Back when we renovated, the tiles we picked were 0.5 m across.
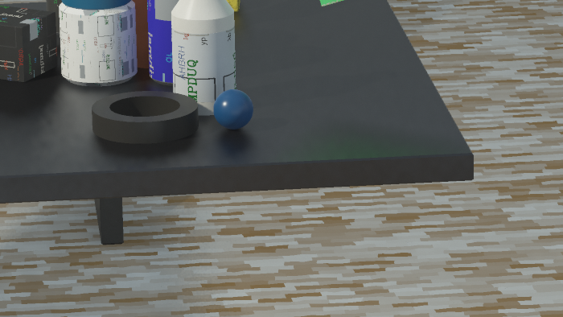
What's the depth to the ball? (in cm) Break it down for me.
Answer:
True size ≈ 4.2 cm
Edges: (213, 109), (252, 109)
Size in pixels = 252 - 213 = 39 px
Focal length ≈ 3020 px
Distance = focal length · true size / size in pixels = 3020 · 4.2 / 39 = 325.2 cm
